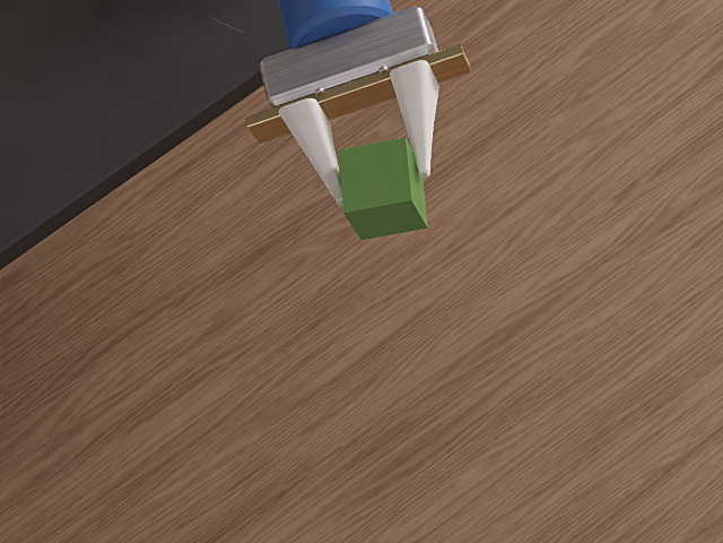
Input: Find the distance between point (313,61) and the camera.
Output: 1.012 m
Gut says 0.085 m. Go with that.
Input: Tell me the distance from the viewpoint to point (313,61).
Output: 1.012 m
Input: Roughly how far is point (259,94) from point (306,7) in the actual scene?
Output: 1.168 m
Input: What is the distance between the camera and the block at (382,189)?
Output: 0.971 m
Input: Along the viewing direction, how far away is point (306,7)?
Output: 1.011 m
